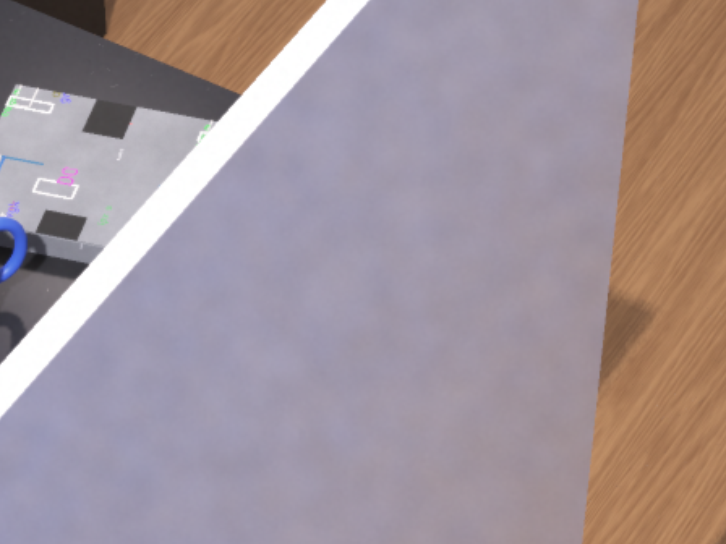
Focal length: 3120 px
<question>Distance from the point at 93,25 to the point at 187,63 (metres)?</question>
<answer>0.12 m</answer>
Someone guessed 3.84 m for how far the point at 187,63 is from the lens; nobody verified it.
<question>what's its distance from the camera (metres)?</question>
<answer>3.73 m</answer>
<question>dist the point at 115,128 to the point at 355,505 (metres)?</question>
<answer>0.48 m</answer>
